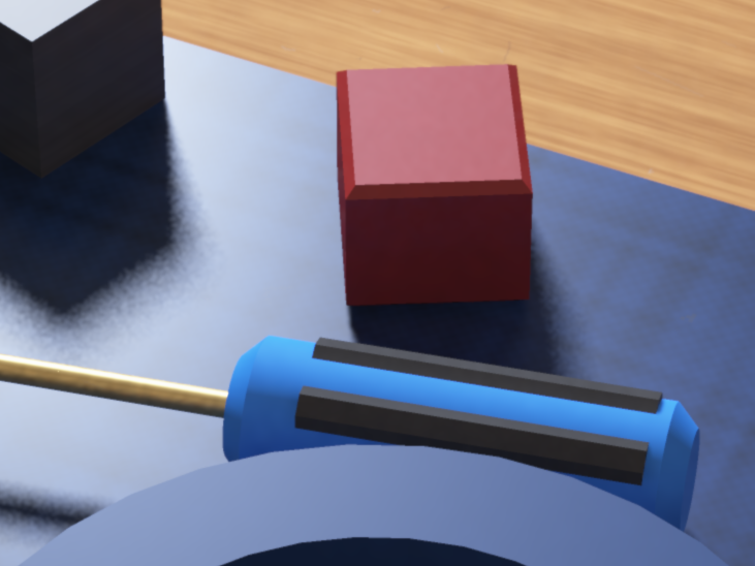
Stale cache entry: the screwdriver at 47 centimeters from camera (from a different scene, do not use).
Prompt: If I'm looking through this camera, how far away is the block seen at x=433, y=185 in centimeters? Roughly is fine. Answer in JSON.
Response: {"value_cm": 55}

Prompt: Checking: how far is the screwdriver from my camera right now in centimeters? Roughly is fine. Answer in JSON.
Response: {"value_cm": 52}

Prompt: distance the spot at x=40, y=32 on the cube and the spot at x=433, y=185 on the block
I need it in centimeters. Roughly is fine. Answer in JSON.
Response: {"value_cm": 6}

